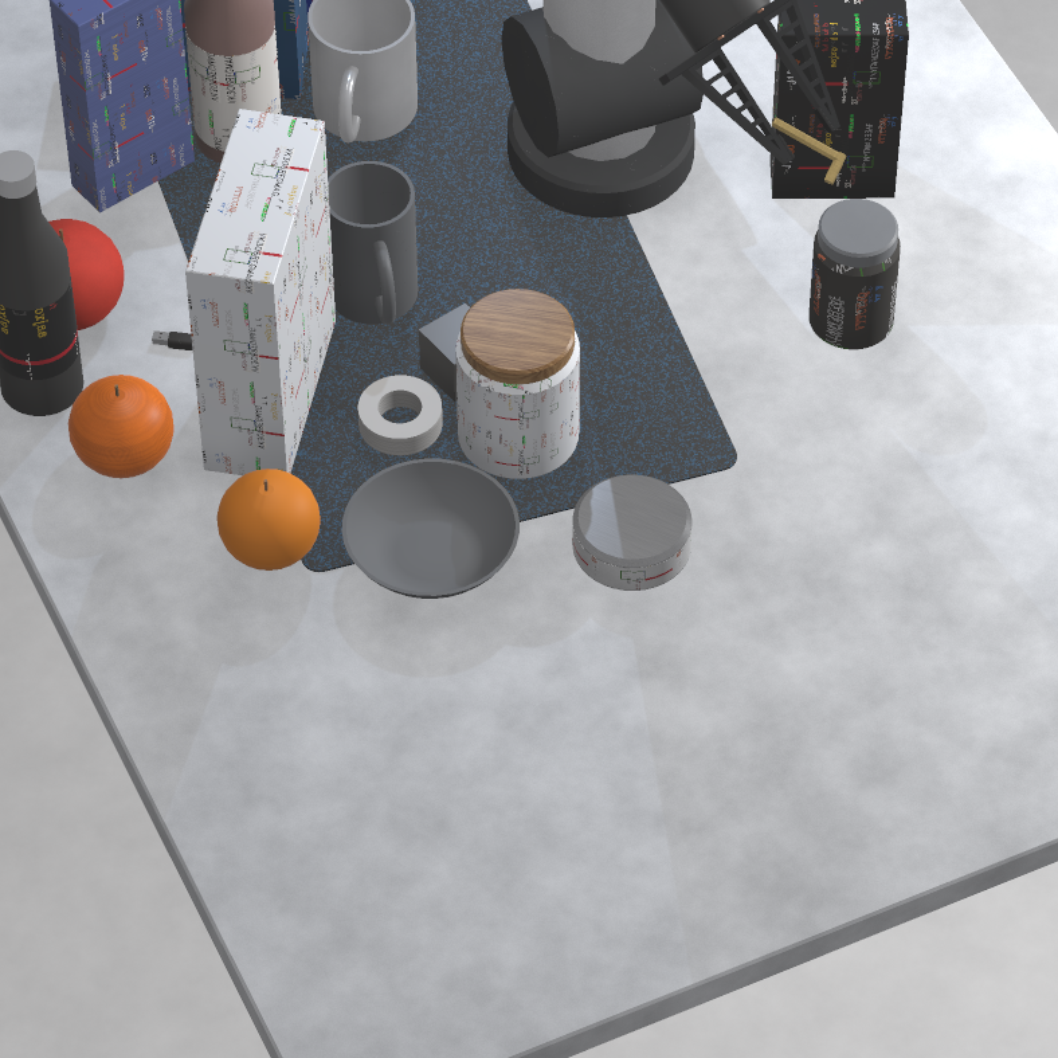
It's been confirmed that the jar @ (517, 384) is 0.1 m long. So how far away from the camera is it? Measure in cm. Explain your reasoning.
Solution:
Physical size = 10.0 cm (from the question)
Endpoints: (517, 289), (517, 478)
Size in the image = 478 − 289 = 189 px
Focal length ≈ 4410 px
Depth = focal length × physical size / size in the image = 4410 × 10.0 / 189 = 233.3 cm
